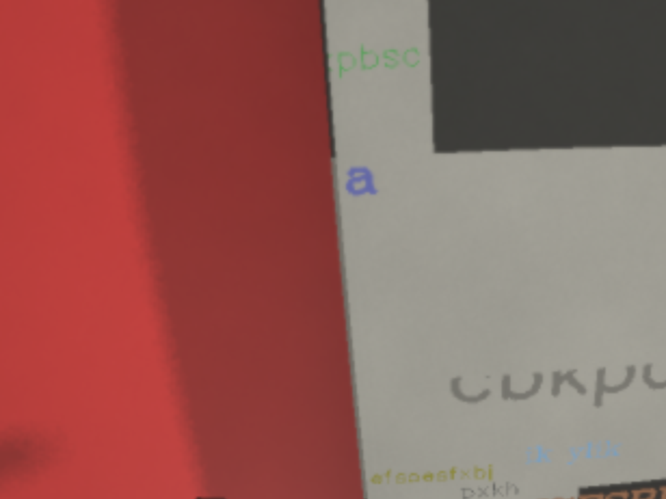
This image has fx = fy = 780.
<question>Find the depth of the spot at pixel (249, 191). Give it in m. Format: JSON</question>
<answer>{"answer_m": 0.165}</answer>
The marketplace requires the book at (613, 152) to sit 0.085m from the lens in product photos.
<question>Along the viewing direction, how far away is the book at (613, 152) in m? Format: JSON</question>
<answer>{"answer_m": 0.132}</answer>
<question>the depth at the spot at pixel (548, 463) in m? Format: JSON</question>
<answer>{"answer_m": 0.162}</answer>
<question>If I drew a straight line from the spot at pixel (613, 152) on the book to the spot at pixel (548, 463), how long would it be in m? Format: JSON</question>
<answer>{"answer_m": 0.071}</answer>
